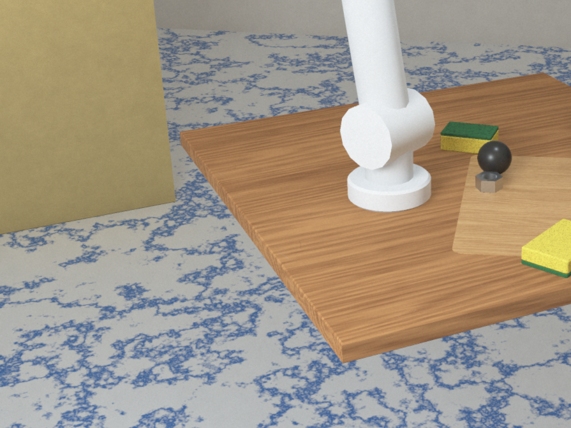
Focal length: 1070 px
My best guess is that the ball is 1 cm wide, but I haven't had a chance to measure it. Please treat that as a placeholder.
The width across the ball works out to 5 cm.
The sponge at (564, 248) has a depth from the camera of 146 cm.
